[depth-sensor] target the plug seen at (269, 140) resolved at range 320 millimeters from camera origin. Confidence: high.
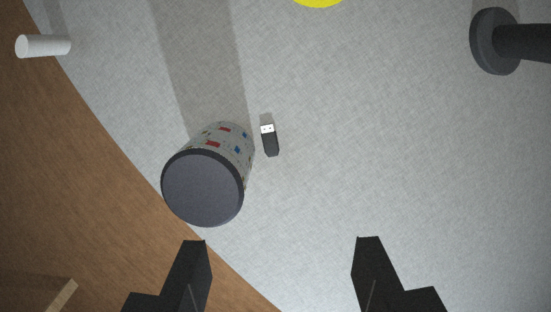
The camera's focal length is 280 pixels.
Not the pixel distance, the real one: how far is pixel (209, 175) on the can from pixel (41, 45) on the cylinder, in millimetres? Roughly 265 millimeters.
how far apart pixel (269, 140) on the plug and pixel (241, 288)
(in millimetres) Roughly 1125 millimeters.
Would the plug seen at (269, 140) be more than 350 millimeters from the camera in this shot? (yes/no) No.
